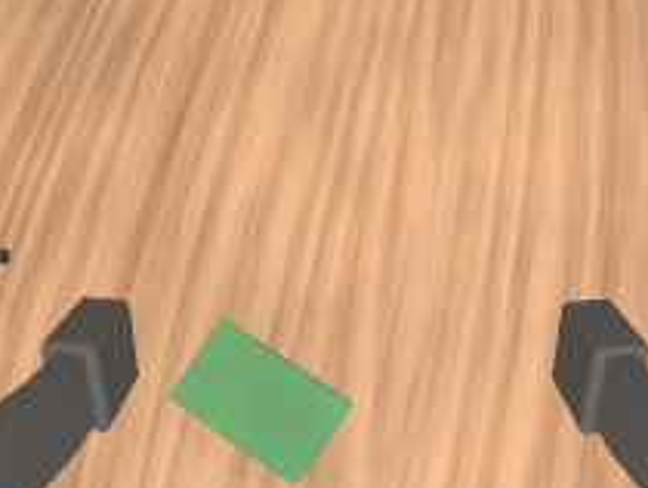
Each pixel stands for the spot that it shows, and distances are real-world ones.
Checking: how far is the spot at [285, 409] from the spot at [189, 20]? 16 cm
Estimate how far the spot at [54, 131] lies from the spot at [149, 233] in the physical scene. 6 cm
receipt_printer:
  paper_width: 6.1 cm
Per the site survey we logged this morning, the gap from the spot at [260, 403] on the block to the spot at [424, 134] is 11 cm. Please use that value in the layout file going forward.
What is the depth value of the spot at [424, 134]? 24 cm
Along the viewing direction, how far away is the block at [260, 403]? 20 cm
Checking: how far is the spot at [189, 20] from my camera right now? 26 cm
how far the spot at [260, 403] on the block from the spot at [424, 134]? 11 cm
